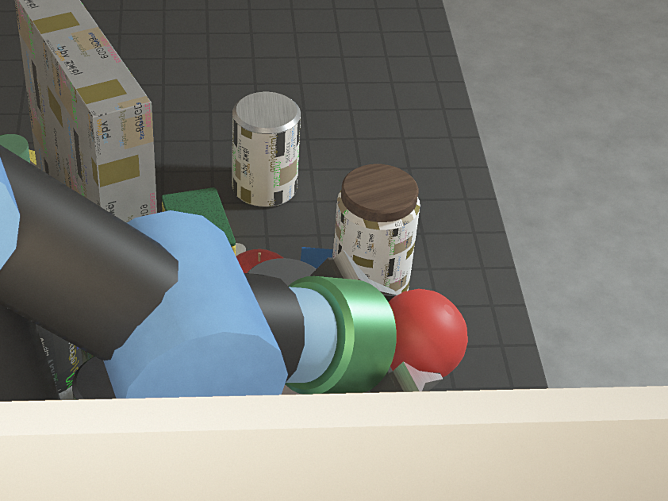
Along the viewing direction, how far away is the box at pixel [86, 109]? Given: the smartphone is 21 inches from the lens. approx. 44.3 inches
